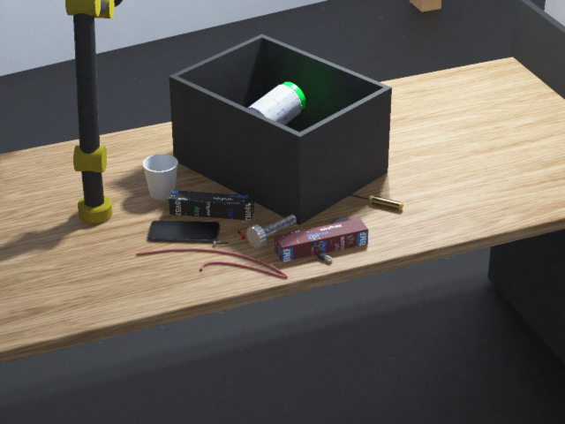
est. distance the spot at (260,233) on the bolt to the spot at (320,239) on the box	0.13 metres
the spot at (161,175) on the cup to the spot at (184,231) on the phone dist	0.15 metres
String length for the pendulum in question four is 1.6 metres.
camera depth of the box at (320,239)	2.73 metres
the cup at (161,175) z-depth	2.88 metres
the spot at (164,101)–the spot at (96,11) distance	2.21 metres
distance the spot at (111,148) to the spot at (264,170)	0.46 metres
